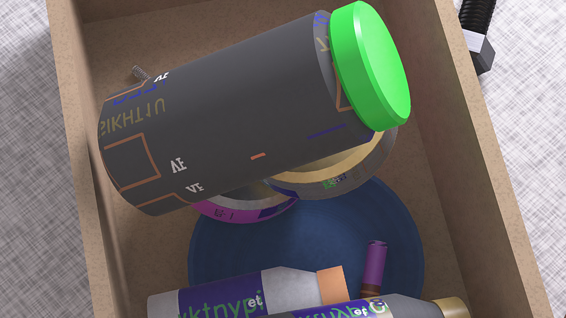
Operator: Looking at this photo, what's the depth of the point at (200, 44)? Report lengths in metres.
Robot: Looks like 0.725 m.
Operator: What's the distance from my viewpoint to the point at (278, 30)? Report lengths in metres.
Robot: Its depth is about 0.532 m.
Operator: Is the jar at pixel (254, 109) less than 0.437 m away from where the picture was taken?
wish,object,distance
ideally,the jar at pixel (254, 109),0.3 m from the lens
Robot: nope
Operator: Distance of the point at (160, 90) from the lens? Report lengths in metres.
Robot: Close to 0.544 m.
